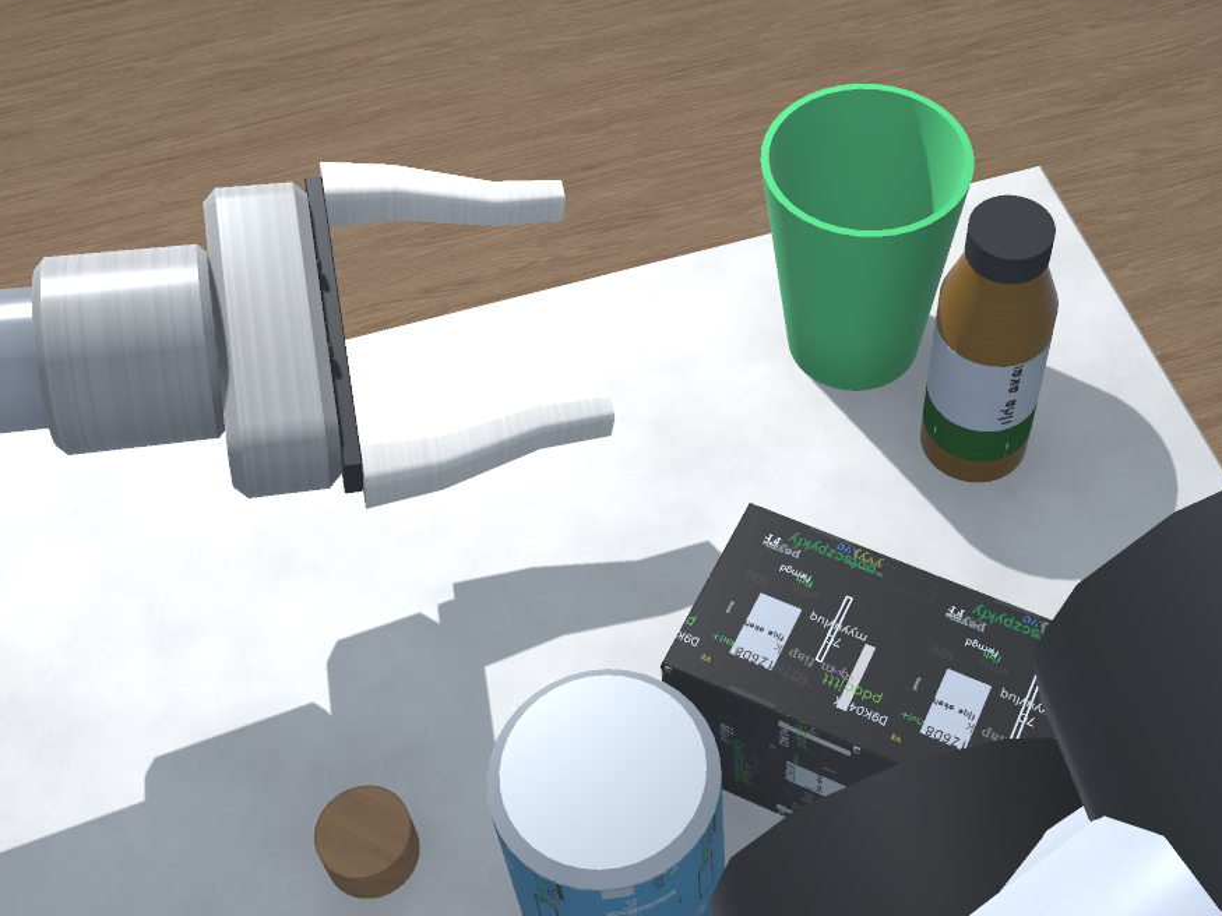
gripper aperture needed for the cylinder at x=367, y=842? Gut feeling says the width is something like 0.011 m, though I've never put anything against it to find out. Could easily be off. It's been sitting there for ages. 0.032 m
